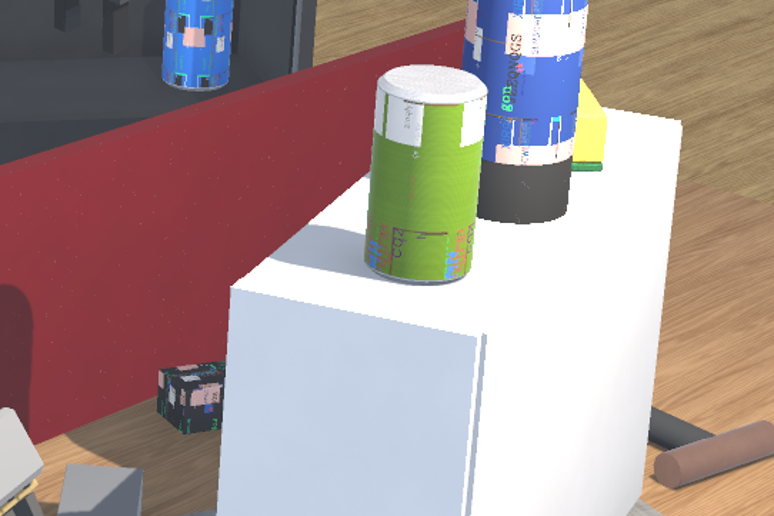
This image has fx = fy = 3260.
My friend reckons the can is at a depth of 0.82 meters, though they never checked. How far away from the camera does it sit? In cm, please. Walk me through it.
Physical size ≈ 13.2 cm
Endpoints: (414, 283), (434, 65)
Size in pixels = √((434 − 414)² + (283 − 65)²) = 219 px
Distance from the camera = focal length × physical size ÷ size in pixels = 3260 × 13.2 ÷ 219 = 196.5 cm
